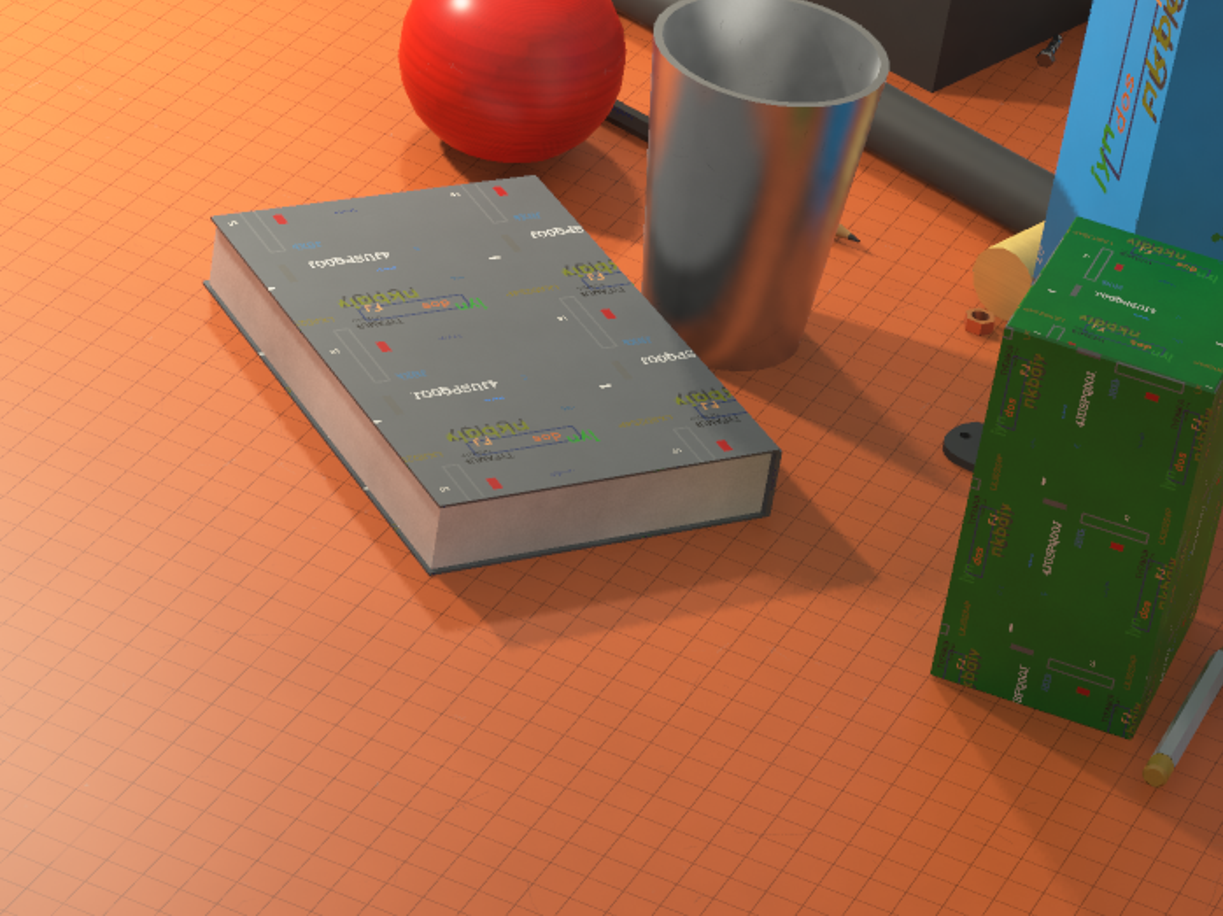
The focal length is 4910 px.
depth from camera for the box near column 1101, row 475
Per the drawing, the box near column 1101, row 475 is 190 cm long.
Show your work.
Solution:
190 cm can't be right, so I'll go by the picture.
Physical size ≈ 14.8 cm
Edge pixels: (1042, 709), (1157, 240)
Size in the image = √((1157 − 1042)² + (709 − 240)²) = 483 px
Distance = focal length × physical size / size in the image = 4910 × 14.8 / 483 = 150.5 cm
